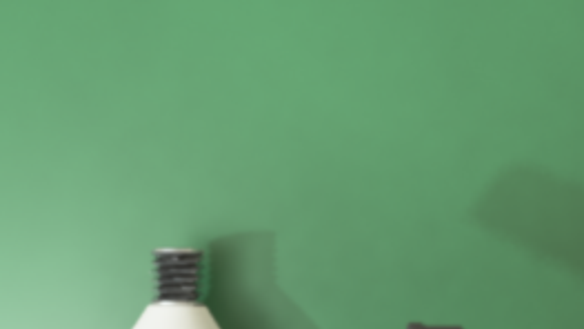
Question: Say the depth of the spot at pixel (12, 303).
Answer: 23.2 cm.

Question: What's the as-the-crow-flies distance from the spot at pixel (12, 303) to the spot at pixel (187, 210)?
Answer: 5.6 cm.

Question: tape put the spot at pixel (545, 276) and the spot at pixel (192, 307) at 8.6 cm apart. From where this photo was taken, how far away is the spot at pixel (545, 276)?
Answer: 22.6 cm.

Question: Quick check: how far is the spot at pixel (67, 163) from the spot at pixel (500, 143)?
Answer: 11.4 cm.

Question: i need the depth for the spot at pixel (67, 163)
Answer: 23.9 cm.

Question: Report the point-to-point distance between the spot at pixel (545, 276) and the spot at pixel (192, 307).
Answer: 8.6 cm.

